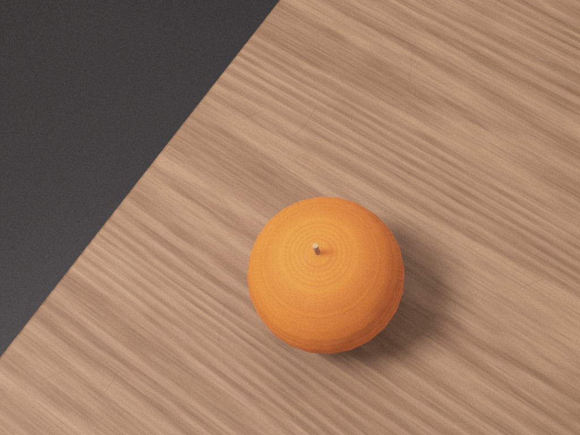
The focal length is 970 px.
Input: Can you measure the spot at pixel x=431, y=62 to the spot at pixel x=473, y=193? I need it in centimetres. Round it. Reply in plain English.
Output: About 8 centimeters, straight-line.
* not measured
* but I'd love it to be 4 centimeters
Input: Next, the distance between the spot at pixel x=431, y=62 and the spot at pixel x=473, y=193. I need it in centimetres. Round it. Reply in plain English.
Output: I'd say 8 centimeters.
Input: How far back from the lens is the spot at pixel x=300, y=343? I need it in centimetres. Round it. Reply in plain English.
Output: 47 centimeters.
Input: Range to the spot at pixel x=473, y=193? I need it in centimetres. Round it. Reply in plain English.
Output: Close to 53 centimeters.
